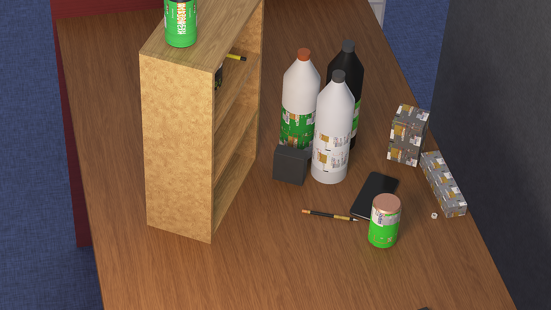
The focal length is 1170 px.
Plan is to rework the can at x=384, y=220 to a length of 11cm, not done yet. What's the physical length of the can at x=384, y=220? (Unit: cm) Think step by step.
Distance from the camera ≈ 266.8 cm
Edge pixels: (380, 248), (388, 193)
Span in pixels = √((388 − 380)² + (248 − 193)²) = 56 px
Real span = distance from the camera × span in pixels ÷ focal length = 266.8 × 56 ÷ 1170 = 12.8 cm
